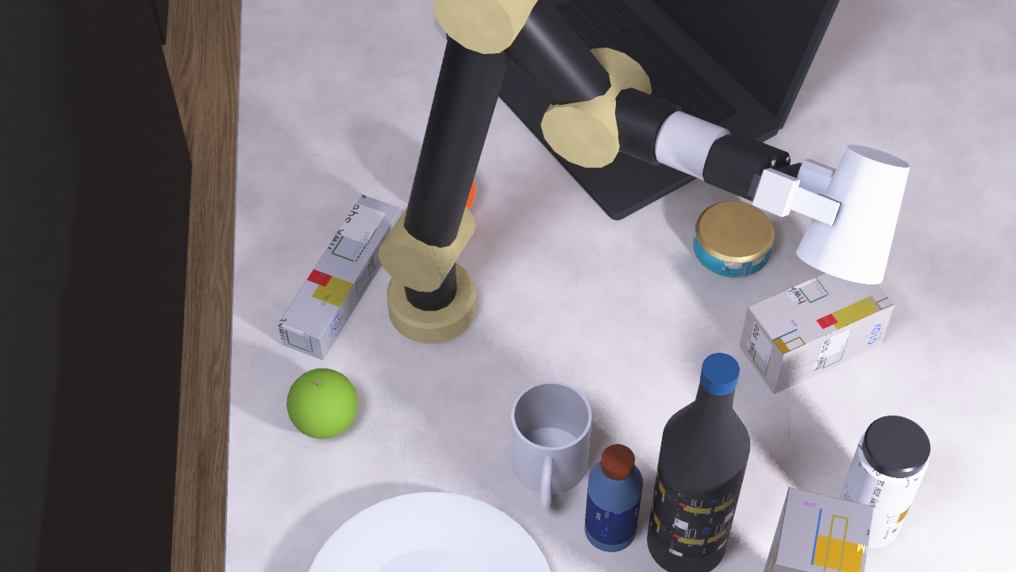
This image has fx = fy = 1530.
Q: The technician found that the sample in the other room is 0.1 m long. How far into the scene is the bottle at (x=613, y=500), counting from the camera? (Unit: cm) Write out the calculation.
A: Physical span ≈ 4.7 cm
Endpoints: (587, 495), (639, 500)
Span in pixels = √((639 - 587)² + (500 - 495)²) = 52 px
Distance from the camera = focal length × physical span / span in pixels = 1530 × 4.7 / 52 = 138.3 cm
